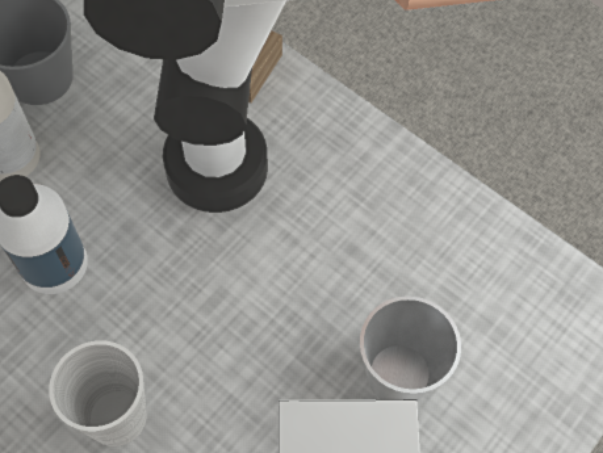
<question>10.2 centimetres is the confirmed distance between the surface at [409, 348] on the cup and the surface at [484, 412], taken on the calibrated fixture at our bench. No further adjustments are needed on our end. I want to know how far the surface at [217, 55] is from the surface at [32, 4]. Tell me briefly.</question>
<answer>It comes to 36.8 centimetres.</answer>
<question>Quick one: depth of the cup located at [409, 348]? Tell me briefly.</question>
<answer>99.7 centimetres.</answer>
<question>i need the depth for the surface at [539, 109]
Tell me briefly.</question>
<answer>It's 247.1 centimetres away.</answer>
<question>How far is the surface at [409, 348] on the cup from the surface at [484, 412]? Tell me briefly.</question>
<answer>I get 10.2 centimetres.</answer>
